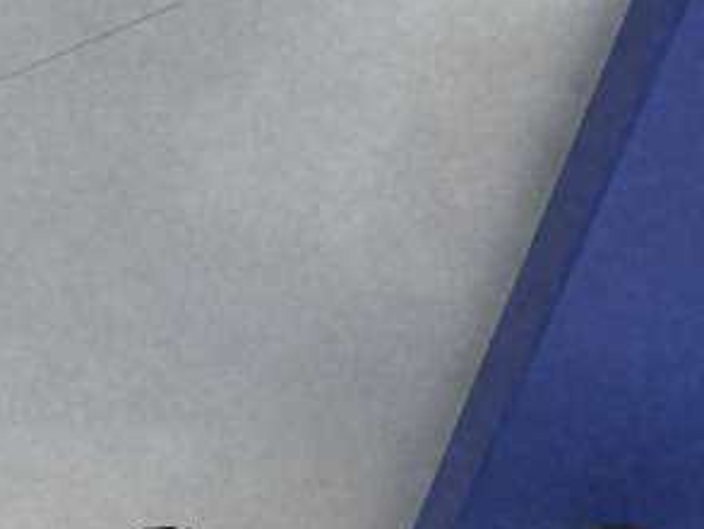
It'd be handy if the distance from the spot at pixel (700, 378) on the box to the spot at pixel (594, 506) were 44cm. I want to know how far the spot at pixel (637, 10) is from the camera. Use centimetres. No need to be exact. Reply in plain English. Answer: 10cm from the camera.
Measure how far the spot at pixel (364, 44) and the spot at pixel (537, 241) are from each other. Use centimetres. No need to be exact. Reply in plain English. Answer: My estimate is 4cm.
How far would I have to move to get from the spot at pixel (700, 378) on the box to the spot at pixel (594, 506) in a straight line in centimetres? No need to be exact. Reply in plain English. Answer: roughly 2cm
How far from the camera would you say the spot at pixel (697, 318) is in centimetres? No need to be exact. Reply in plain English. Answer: I'd estimate 10cm.
